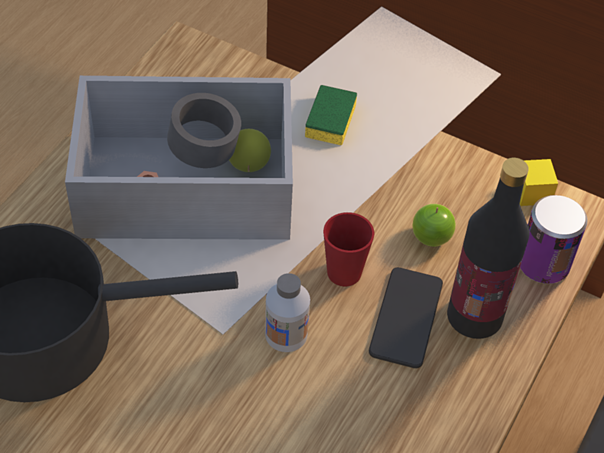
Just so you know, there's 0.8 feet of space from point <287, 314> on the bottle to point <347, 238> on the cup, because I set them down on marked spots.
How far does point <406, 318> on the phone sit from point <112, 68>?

6.3 feet

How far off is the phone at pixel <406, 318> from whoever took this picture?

7 feet

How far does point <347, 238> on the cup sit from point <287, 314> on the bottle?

0.8 feet

